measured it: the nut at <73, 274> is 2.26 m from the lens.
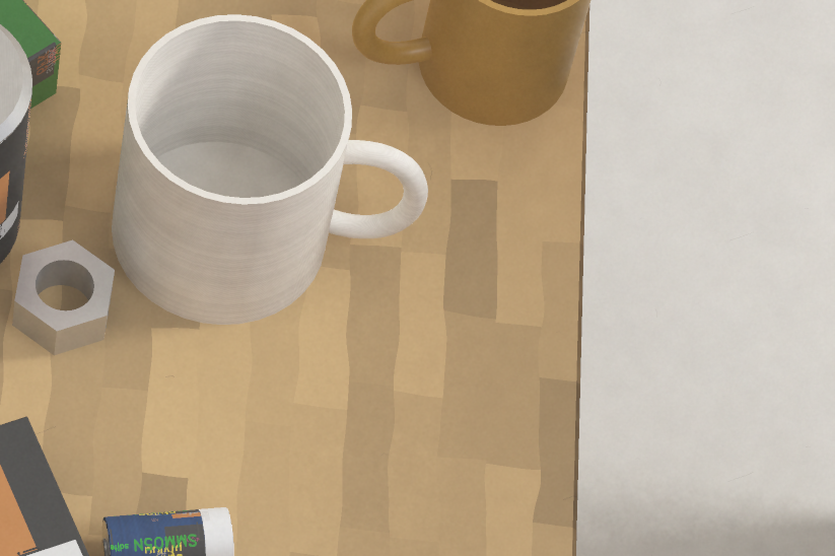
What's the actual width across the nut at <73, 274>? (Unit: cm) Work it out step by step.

Depth = 226.0 cm, as given
Edges: (16, 289), (108, 305)
Span in the image = sqrt((108 - 16)^2 + (305 - 289)^2) = 93 px
Focal length: about 4260 px
True span = depth * span in the image / focal length = 226.0 * 93 / 4260 = 4.9 cm
